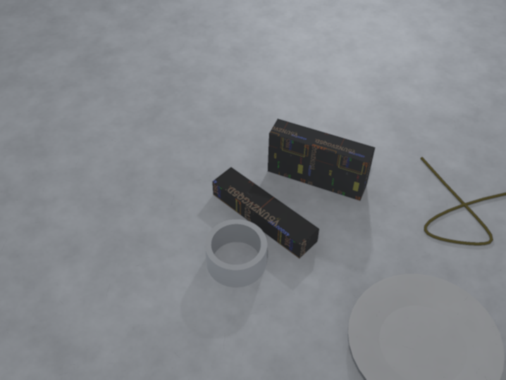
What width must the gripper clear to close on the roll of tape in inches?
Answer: The roll of tape has a width of 3.6 in.
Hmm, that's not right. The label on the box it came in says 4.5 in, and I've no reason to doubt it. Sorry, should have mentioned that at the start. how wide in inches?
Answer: In reality, the roll of tape is 4.5 in wide.
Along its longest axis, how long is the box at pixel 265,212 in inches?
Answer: The longest visible dimension of the box at pixel 265,212 is 9.8 in.
